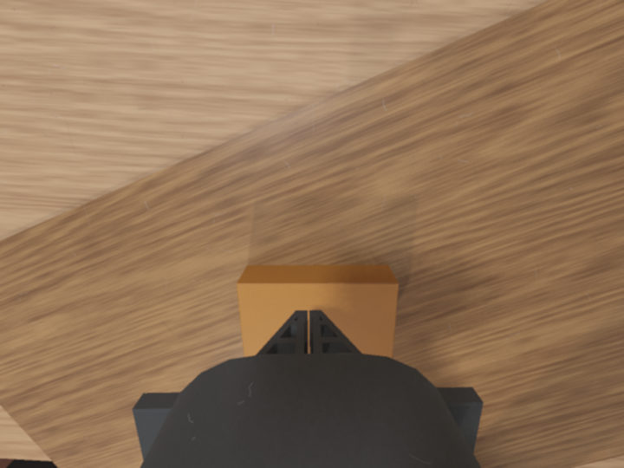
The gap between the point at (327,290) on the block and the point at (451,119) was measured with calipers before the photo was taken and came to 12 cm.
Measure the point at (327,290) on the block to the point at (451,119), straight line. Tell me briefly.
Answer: From what you told me, 12 cm.
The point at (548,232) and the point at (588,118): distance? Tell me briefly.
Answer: Straight line: 6.7 cm.
